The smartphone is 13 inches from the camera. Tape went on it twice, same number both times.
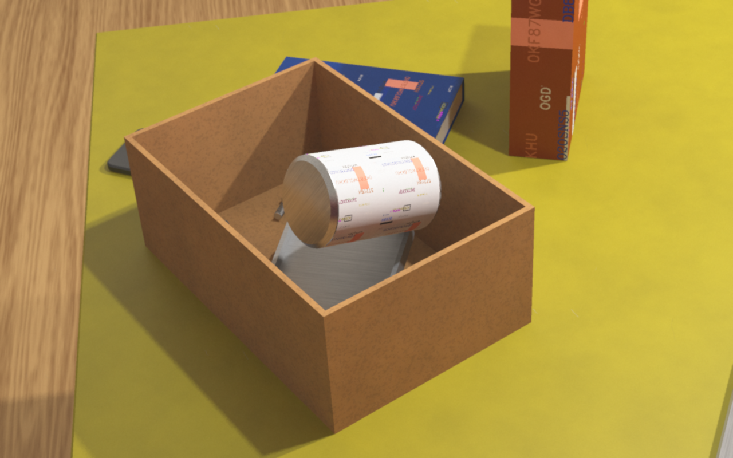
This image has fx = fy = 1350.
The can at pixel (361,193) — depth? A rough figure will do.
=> 41 inches.
